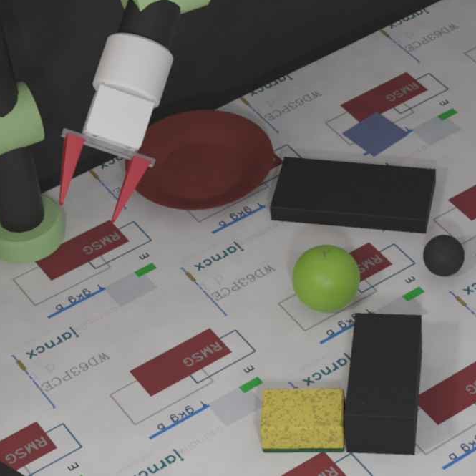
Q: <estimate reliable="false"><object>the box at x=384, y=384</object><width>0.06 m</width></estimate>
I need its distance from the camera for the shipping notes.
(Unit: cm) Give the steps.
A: Physical size ~ 7.4 cm
Endpoints: (348, 381), (418, 386)
Apparent size = sqrt((418 - 348)**2 + (386 - 381)**2) = 70 px
Focal length ~ 1890 px
Depth = focal length * physical size / apparent size = 1890 * 7.4 / 70 = 199.8 cm
